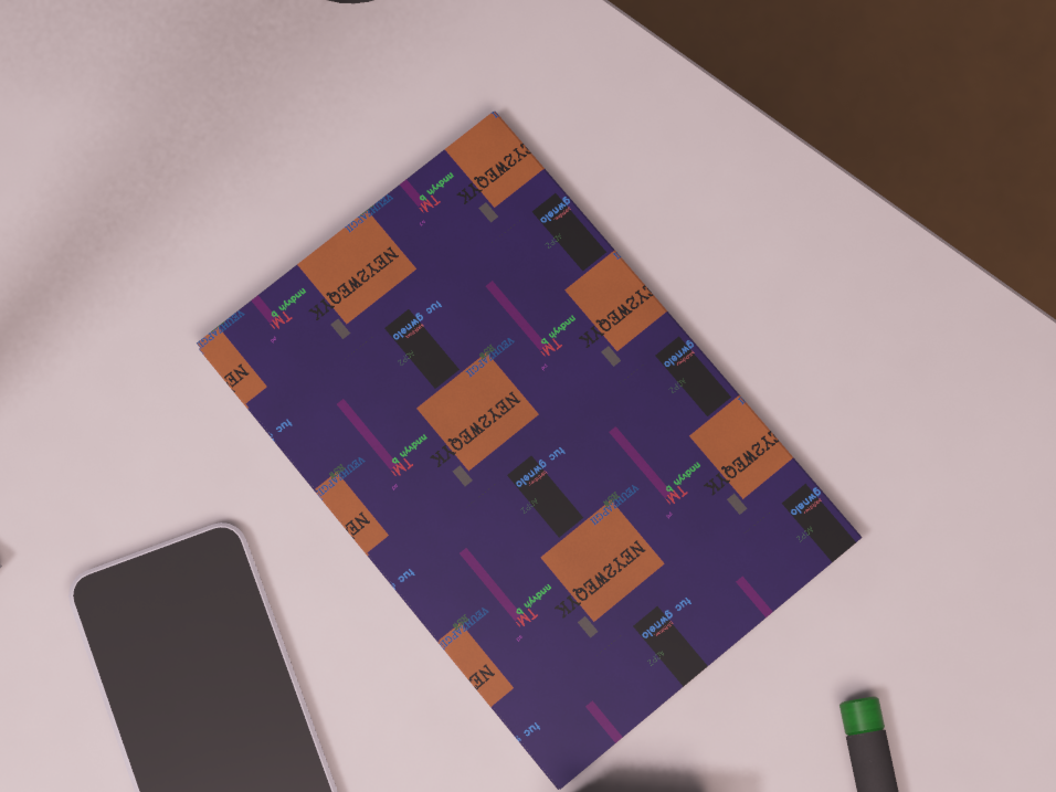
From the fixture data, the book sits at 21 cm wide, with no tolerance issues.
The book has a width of 21 cm.
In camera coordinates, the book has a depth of 109.9 cm.
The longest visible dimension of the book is 30.5 cm.
